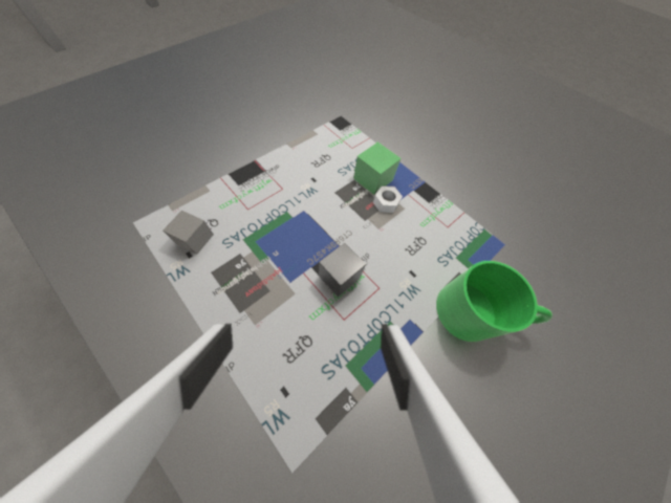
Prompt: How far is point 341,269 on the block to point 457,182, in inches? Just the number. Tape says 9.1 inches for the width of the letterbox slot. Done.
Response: 12.1

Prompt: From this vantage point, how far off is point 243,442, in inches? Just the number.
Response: 10.9

